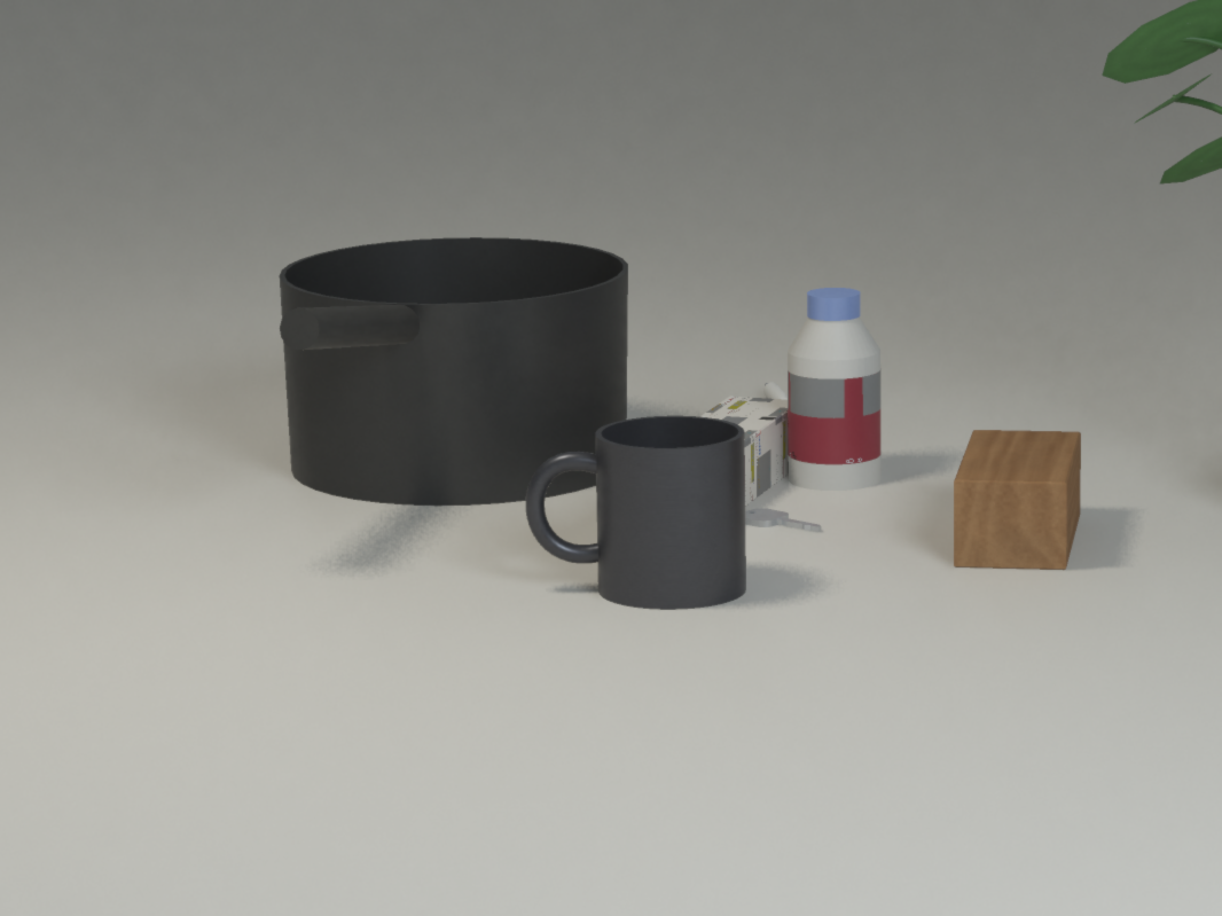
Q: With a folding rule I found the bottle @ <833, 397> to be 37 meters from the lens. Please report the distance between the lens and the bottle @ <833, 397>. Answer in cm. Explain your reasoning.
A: 37 meters can't be right, so I'll go by the picture.
Physical size ~ 11.3 cm
Opposite edges: (834, 288), (834, 490)
Apparent size = 490 - 288 = 202 px
Focal length ~ 4570 px
Depth = focal length * physical size / apparent size = 4570 * 11.3 / 202 = 255.6 cm
